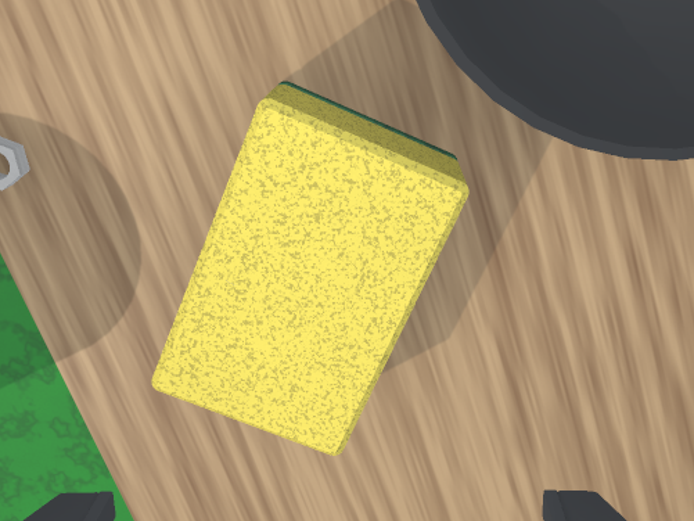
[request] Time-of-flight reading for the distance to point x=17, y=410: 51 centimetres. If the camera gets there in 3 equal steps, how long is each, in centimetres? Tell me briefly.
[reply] That comes to 17 centimetres.
